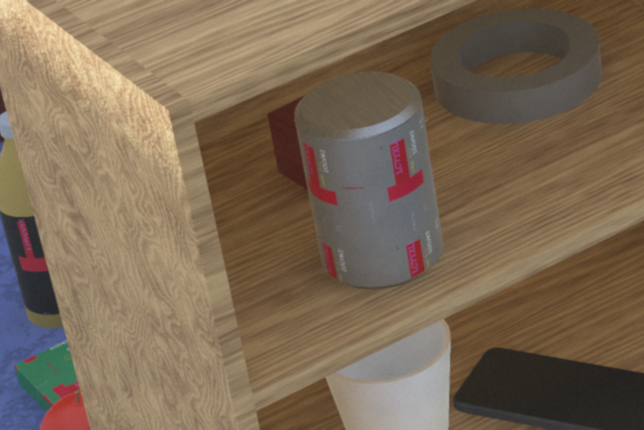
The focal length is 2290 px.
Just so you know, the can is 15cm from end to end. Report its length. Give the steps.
Physical size = 15.0 cm (as stated)
So the length is 15.0 cm.
